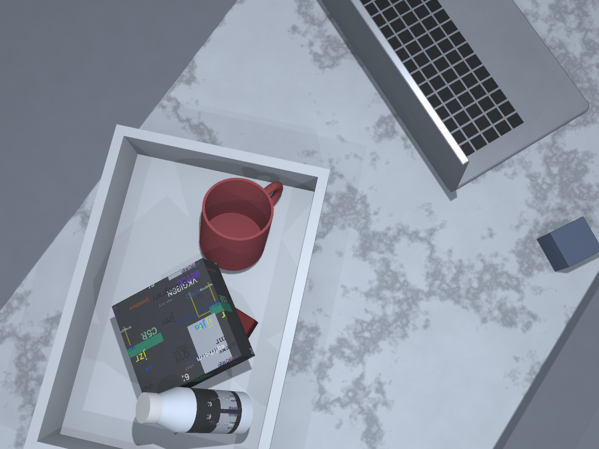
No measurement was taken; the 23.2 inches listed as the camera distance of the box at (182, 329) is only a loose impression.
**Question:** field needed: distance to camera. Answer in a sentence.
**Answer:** The z-distance from the camera to the box at (182, 329) is 27.5 inches.

